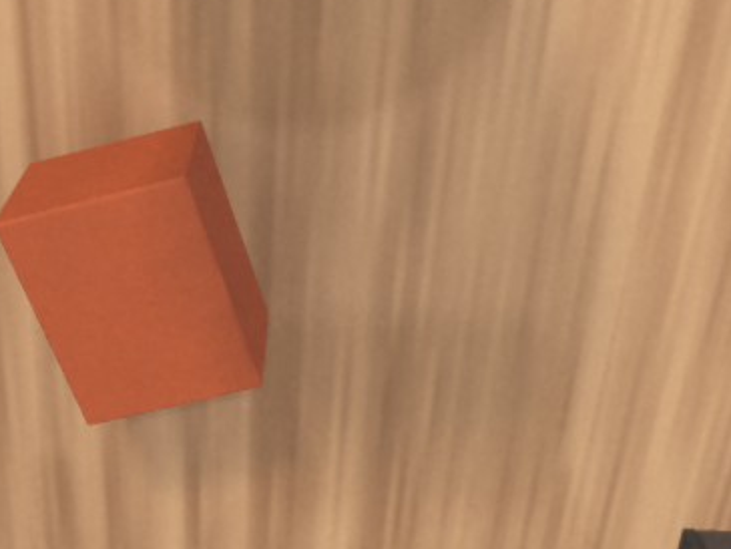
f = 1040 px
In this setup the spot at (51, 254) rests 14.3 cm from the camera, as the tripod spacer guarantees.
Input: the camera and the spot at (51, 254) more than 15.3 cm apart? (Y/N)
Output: N
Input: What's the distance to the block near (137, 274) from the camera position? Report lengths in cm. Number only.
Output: 14.5
